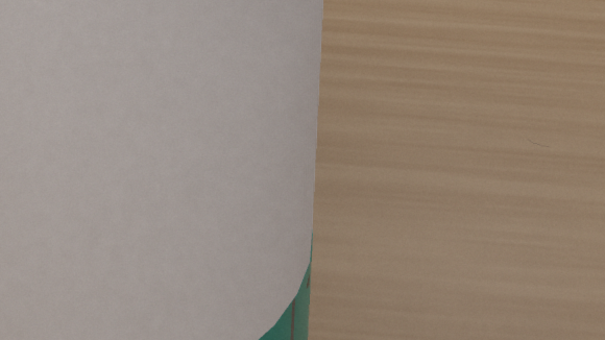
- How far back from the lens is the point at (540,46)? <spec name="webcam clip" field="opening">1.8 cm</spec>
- approximately 57.1 cm
